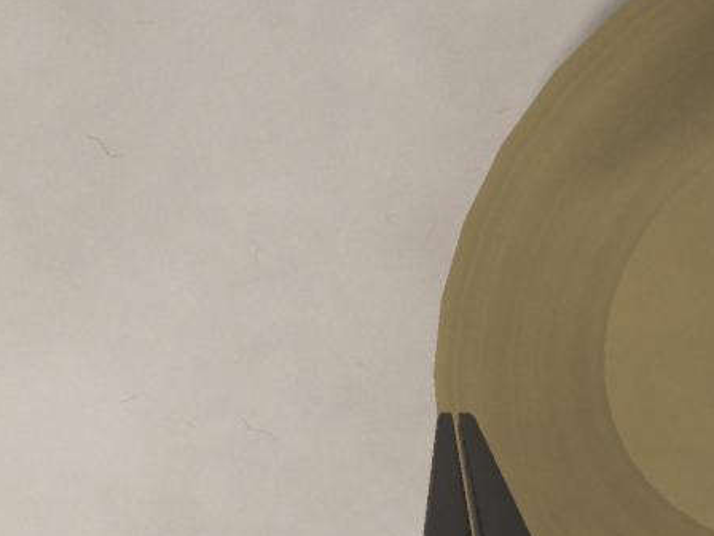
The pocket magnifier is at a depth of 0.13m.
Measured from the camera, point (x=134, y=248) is 0.17m away.
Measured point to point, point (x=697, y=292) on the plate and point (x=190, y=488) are 0.15m apart.
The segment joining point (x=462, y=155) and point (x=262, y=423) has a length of 0.09m.
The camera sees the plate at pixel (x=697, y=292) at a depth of 0.16m.
